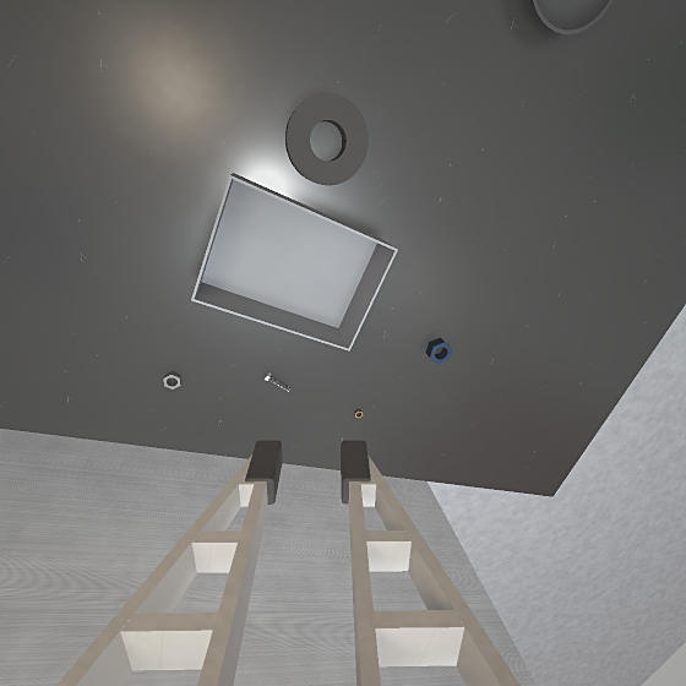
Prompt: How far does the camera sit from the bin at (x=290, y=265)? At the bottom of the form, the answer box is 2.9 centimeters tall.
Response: Approximately 39.1 centimeters.

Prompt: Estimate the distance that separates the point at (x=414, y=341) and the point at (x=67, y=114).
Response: Around 38.5 centimeters, point to point.

